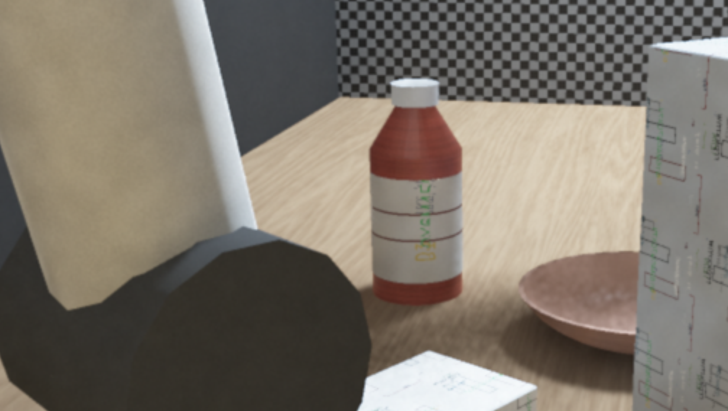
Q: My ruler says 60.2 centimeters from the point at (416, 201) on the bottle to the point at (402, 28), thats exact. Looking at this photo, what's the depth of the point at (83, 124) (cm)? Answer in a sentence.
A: It's 25.3 centimetres away.
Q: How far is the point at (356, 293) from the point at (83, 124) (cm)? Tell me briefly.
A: Straight line: 7.7 centimetres.
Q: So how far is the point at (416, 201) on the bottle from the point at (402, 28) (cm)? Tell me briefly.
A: According to the information above, 60.2 centimetres.
